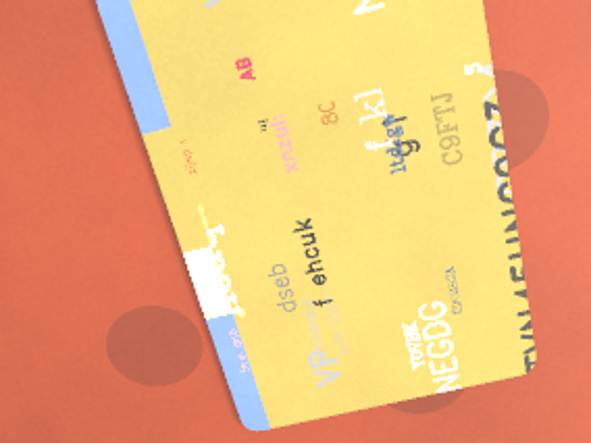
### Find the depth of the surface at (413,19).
The camera is 0.143 metres from the surface at (413,19).

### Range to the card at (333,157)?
Its depth is about 0.153 metres.

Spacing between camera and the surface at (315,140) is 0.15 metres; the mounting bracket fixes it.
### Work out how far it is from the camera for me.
It's 0.15 metres away.

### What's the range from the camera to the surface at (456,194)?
It's 0.156 metres away.

